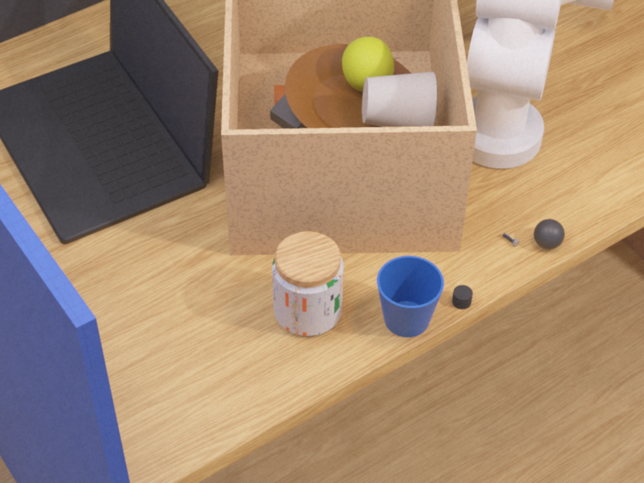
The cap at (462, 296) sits 161 cm from the camera.
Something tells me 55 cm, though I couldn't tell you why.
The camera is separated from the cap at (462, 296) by 161 cm.
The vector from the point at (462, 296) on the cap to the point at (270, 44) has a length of 54 cm.
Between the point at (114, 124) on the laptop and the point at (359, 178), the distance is 43 cm.
